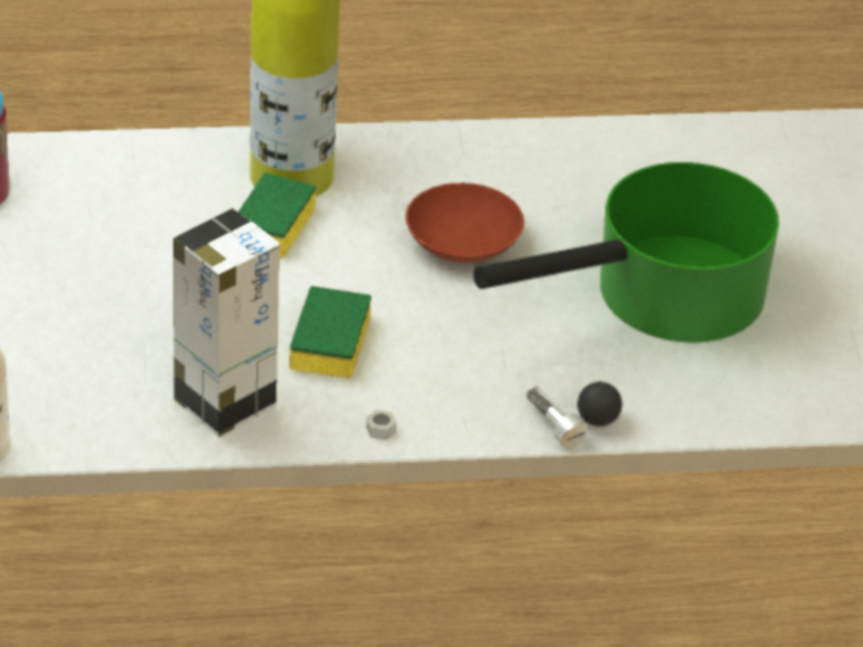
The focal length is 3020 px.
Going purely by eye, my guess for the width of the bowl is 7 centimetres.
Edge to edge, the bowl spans 12 centimetres.
